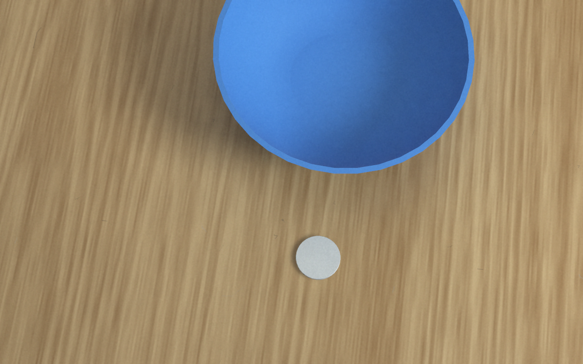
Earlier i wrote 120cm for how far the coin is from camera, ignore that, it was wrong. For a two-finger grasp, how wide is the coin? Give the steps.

Distance from the camera ≈ 53.6 cm
Edges: (295, 257), (340, 257)
Span in the image = 340 - 295 = 45 px
Focal length ≈ 1010 px
Real span = distance from the camera · span in the image / focal length = 53.6 · 45 / 1010 = 2.4 cm
